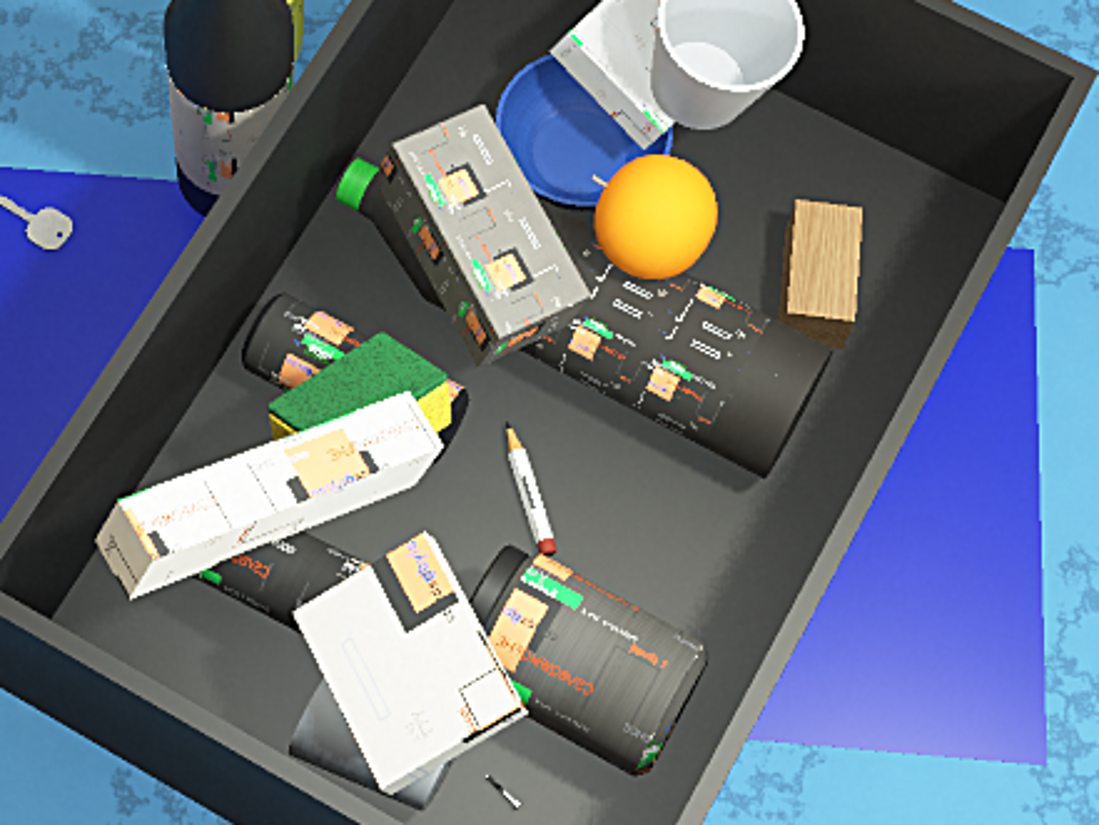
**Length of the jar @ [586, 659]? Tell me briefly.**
close to 0.13 metres

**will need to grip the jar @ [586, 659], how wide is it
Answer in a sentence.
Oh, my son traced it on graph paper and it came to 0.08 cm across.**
That 0.08 cm doesn't fit this picture. I'd estimate 0.08 metres.

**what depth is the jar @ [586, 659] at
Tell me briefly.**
Maybe 1.54 metres.

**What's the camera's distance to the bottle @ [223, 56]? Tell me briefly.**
About 1.58 metres from the camera.

